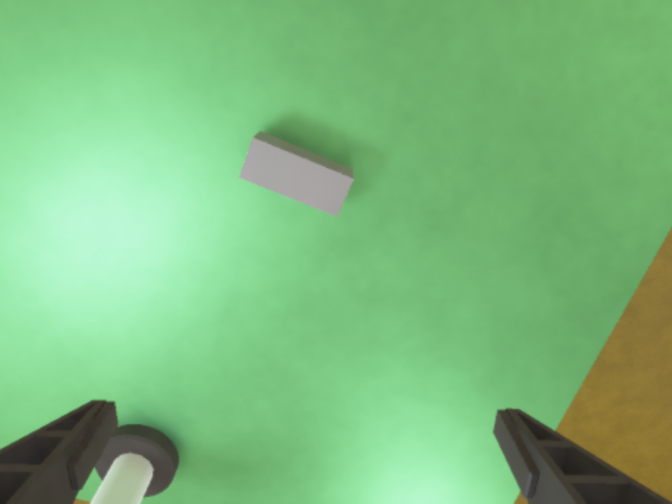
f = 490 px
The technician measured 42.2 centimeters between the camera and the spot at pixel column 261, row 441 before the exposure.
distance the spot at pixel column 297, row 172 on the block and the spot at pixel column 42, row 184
18.8 centimeters.
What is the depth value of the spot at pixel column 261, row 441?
42.2 centimeters.
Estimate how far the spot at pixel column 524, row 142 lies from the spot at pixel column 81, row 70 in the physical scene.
29.6 centimeters.
